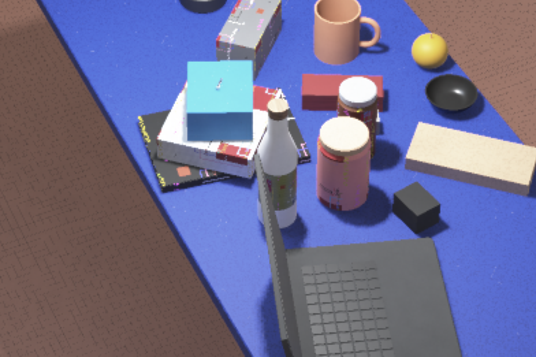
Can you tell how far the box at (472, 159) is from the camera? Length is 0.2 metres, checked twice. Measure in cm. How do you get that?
Real size ~ 20.0 cm (from the question)
Edges: (410, 145), (534, 172)
Size in the image = sqrt((534 - 410)**2 + (172 - 145)**2) = 127 px
Focal length ~ 1790 px
Depth = focal length * real size / size in the image = 1790 * 20.0 / 127 = 281.9 cm
